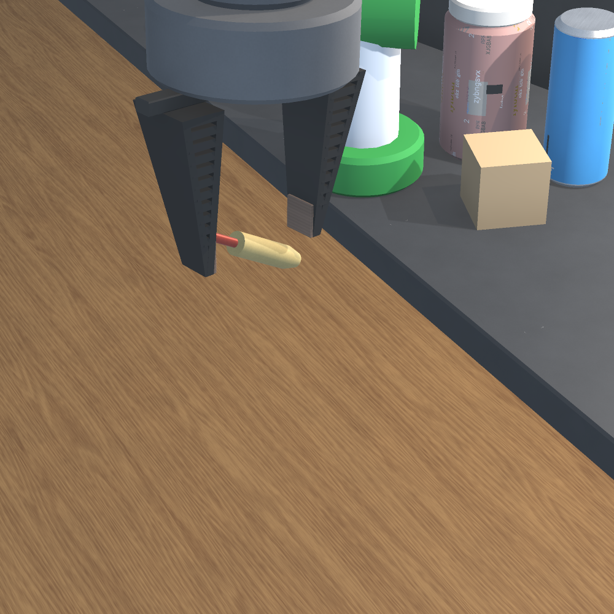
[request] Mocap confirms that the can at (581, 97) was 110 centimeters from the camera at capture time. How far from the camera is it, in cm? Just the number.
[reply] 110
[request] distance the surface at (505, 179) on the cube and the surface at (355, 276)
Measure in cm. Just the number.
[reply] 114.8
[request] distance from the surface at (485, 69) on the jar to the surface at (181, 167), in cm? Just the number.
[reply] 62.4
